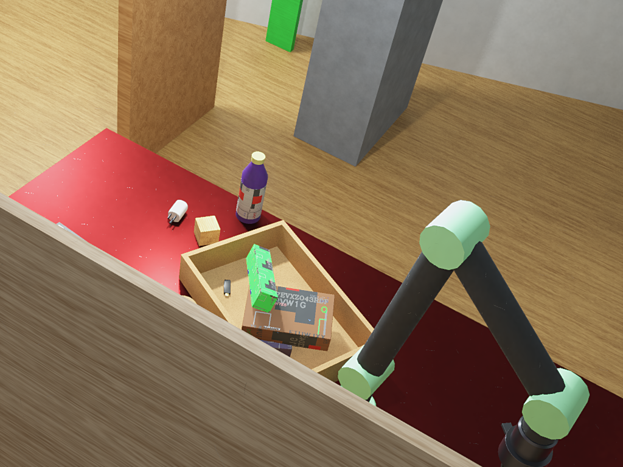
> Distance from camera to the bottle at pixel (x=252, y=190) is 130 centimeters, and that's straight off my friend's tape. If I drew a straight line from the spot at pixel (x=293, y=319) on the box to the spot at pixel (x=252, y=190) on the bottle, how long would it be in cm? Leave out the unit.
27
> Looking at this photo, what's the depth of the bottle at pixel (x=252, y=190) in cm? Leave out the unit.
130
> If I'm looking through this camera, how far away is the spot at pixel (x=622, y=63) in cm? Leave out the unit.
283
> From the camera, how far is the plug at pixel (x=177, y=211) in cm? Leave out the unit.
131
